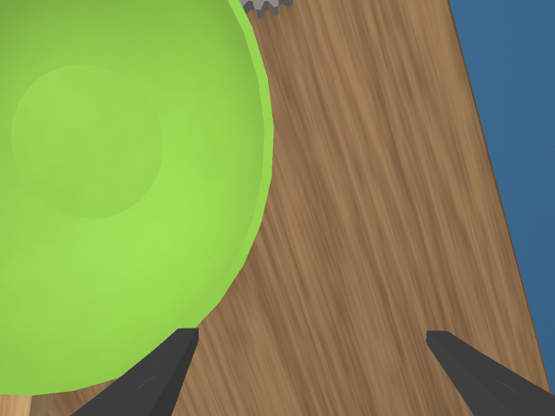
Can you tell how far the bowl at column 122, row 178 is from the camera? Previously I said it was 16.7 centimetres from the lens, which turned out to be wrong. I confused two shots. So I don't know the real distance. 18.5 centimetres, roughly.
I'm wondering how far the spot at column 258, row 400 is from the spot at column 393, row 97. ~16.7 centimetres
